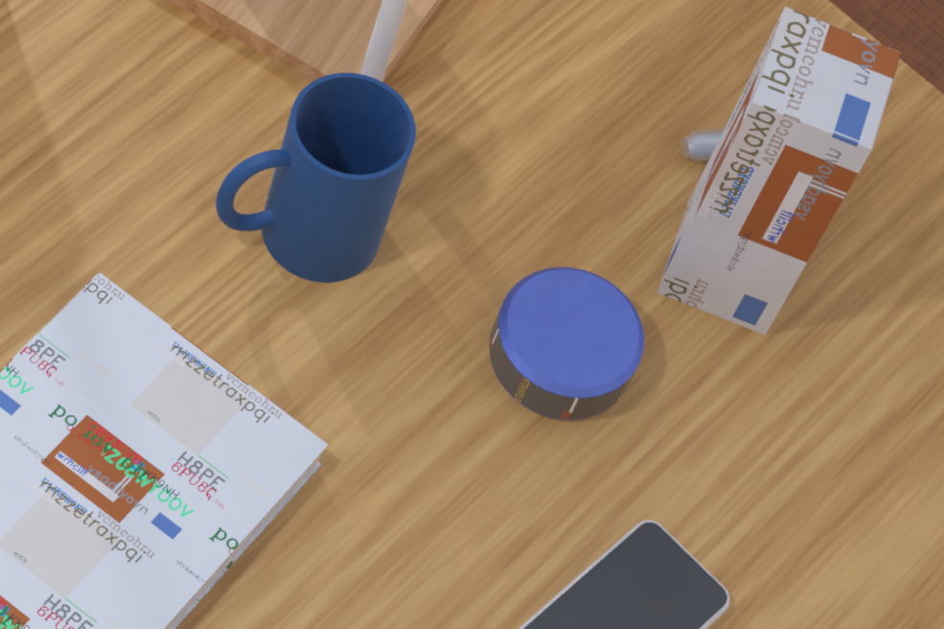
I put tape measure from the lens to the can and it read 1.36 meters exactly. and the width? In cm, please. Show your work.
Depth ≈ 136.0 cm (from the question)
Edges: (499, 309), (632, 376)
Apparent size = √((632 − 499)² + (376 − 309)²) = 149 px
Focal length ≈ 3000 px
True size = depth × apparent size ÷ focal length = 136.0 × 149 ÷ 3000 = 6.8 cm
